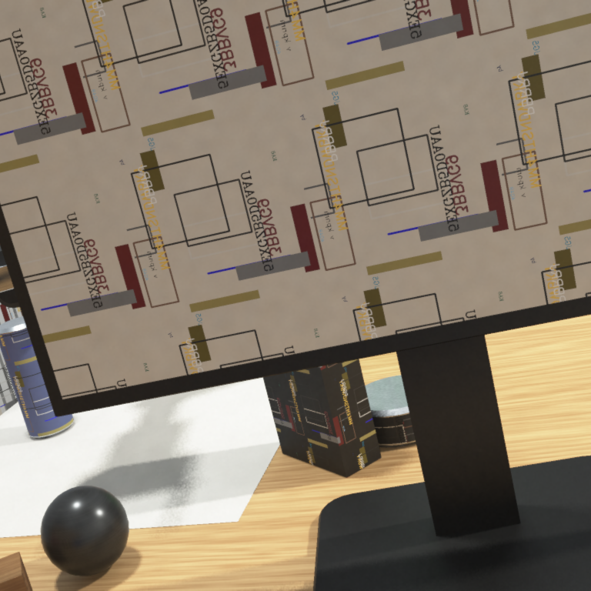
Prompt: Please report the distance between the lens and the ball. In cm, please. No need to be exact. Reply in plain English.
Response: The ball sits about 63 cm away.

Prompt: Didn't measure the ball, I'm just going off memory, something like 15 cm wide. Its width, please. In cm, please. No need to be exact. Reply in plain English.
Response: That'd be about 6 cm.

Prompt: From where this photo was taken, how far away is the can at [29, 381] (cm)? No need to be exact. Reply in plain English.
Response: That's 96 cm.

